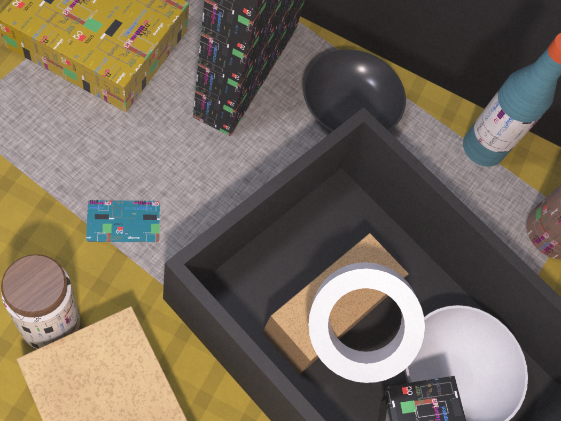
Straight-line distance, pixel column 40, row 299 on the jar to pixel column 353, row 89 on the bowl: 52.2 centimeters.
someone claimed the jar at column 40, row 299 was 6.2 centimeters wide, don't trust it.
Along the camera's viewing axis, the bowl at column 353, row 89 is 104.1 centimeters out.
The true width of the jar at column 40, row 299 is 6.5 centimeters.
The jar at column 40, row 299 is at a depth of 72.7 centimeters.
